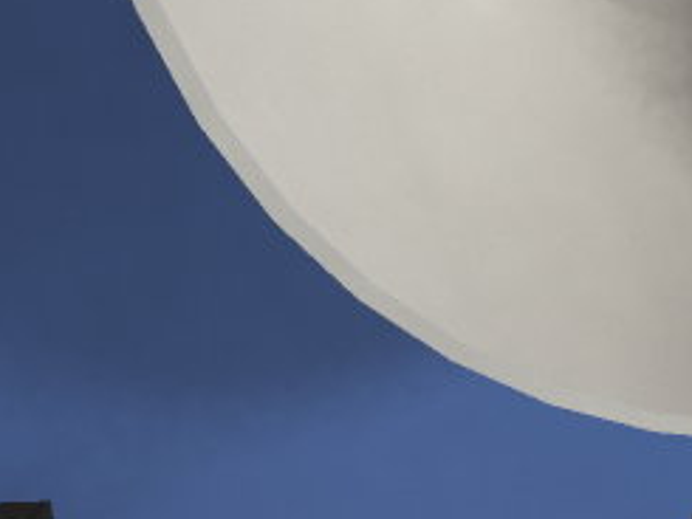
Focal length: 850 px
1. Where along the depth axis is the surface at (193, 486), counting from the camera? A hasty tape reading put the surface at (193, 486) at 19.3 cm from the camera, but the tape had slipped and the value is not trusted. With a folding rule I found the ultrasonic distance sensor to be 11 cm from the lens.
20.5 cm
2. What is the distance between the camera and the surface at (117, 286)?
18.8 cm
